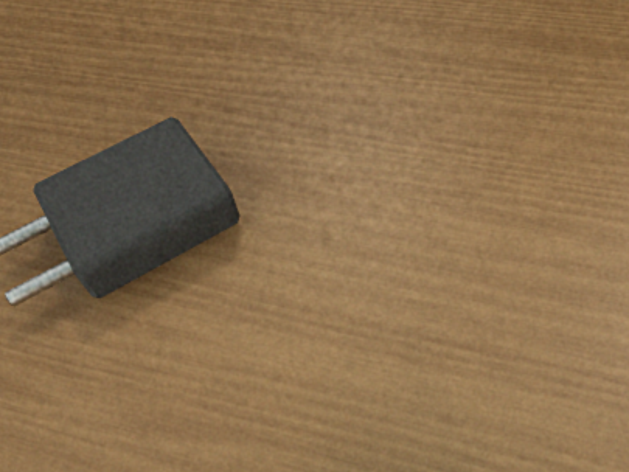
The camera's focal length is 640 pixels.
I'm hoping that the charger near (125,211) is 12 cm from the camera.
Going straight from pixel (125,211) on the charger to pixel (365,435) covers 8.6 cm.
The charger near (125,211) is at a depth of 17.1 cm.
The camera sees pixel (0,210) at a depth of 19.8 cm.
